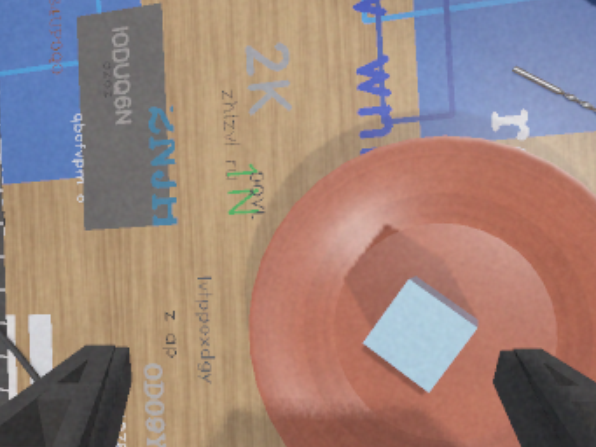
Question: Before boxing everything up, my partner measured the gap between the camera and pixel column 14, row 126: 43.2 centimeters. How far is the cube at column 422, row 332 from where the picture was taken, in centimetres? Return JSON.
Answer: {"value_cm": 32.1}

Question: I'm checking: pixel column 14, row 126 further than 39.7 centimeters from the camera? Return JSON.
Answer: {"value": true}

